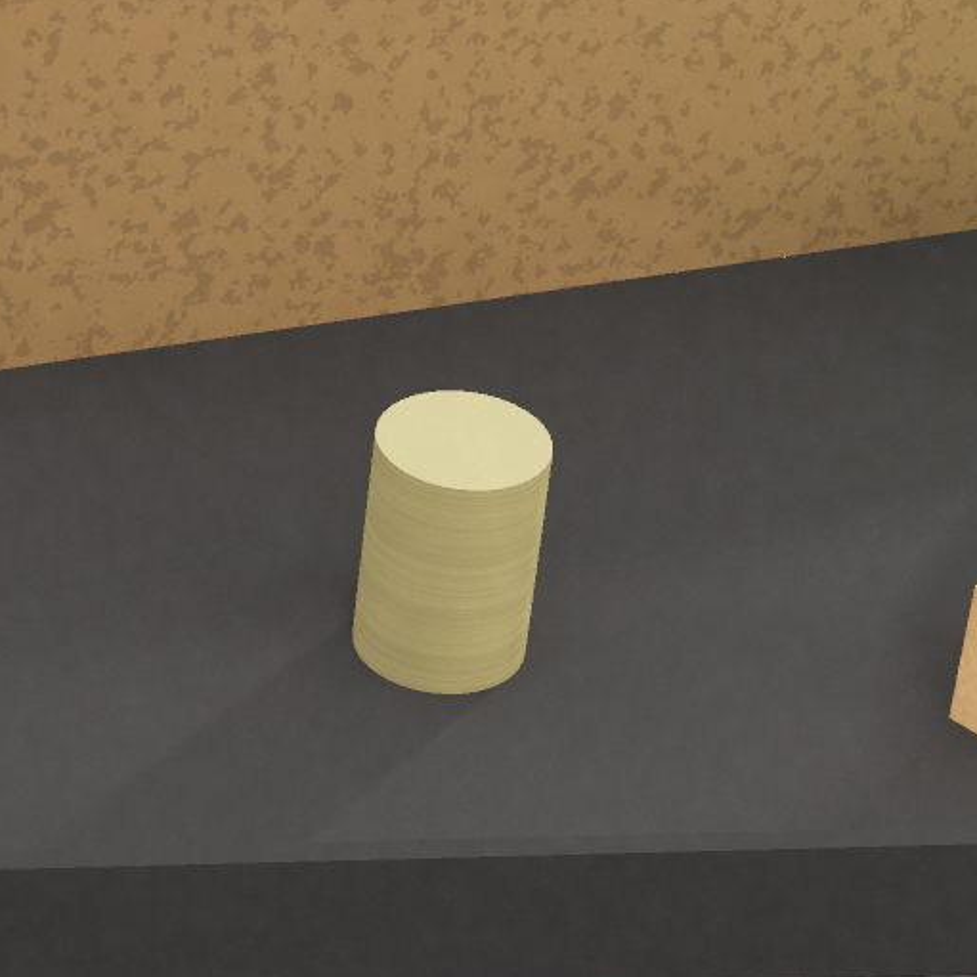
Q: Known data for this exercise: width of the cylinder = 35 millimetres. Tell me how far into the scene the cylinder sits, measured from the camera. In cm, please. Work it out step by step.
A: Actual size = 3.5 cm (from the question)
Edges: (363, 532), (538, 552)
Size in pixels = √((538 - 363)² + (552 - 532)²) = 176 px
Focal length ≈ 5200 px
Distance from the camera = focal length × actual size / size in pixels = 5200 × 3.5 / 176 = 103.4 cm
